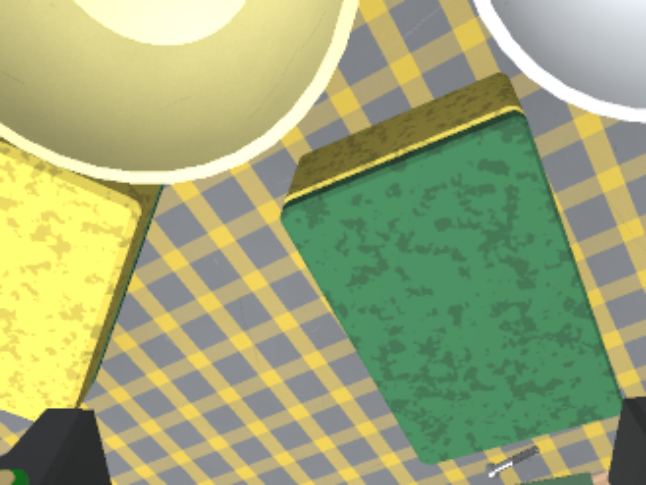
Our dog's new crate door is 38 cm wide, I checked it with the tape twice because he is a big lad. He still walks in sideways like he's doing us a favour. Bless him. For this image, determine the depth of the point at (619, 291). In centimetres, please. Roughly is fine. 20 cm.
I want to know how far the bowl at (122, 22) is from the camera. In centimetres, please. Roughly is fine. 17 cm.
